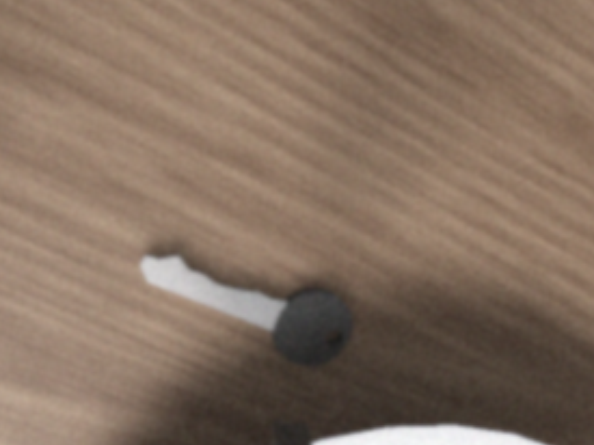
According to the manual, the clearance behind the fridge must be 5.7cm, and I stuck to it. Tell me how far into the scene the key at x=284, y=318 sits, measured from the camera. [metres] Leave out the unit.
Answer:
0.15
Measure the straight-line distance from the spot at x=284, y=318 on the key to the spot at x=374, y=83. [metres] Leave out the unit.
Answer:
0.054
